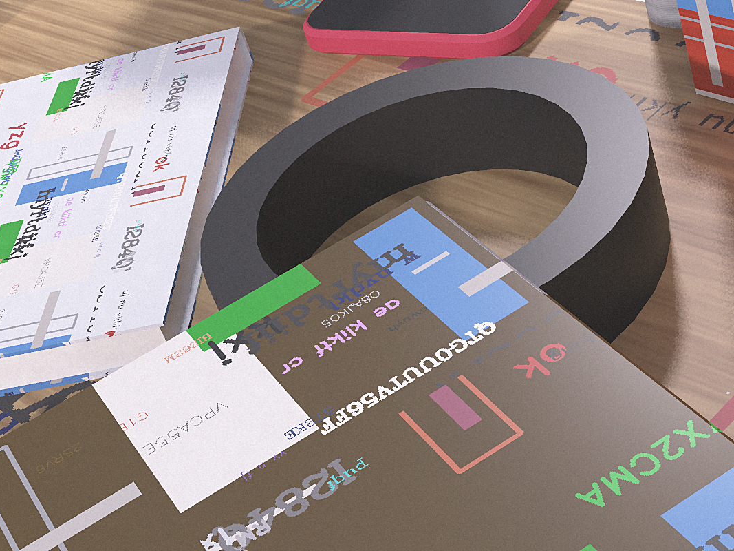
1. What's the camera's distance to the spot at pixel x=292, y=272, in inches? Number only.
11.3
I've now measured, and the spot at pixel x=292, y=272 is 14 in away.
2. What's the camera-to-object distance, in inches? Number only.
14
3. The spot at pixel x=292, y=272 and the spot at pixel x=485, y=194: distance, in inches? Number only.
5.6
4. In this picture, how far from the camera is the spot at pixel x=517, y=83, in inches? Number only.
18.6
